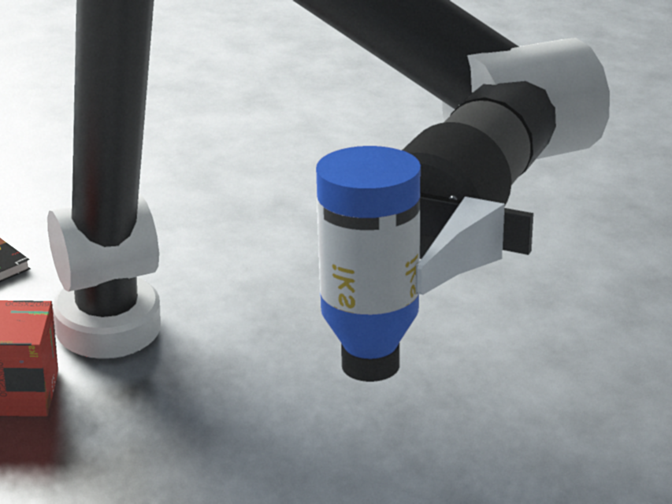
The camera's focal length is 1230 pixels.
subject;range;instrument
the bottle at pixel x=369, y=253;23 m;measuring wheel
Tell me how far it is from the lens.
That 23 m doesn't fit this picture. I'd estimate 22.7 inches.
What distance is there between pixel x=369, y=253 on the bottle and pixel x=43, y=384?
about 21.4 inches
